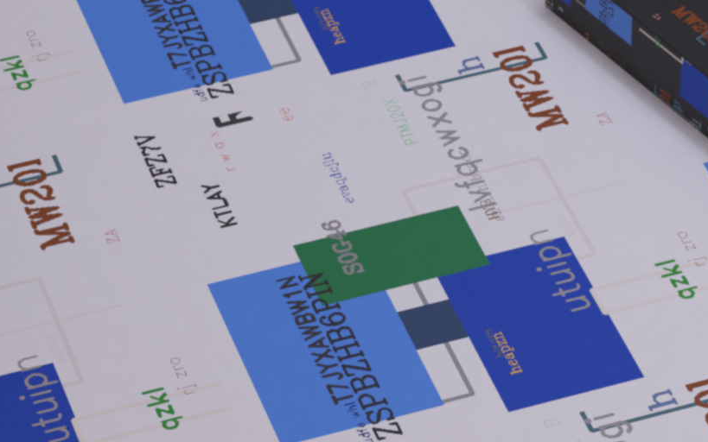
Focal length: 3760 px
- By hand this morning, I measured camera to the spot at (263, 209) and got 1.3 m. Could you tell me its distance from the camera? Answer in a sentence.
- The spot at (263, 209) is at a depth of 1.3 m.
